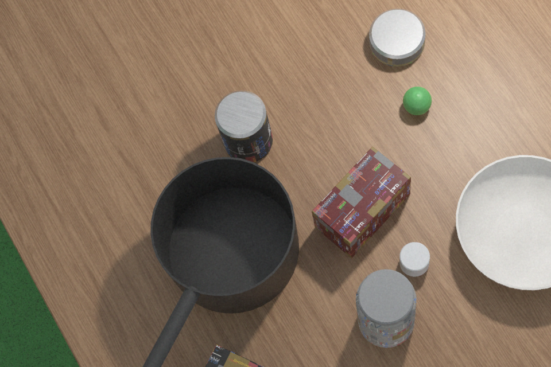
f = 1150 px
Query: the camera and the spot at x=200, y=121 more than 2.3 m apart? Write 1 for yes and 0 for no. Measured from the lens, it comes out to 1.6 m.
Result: 0
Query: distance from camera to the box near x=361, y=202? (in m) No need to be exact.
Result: 1.5 m
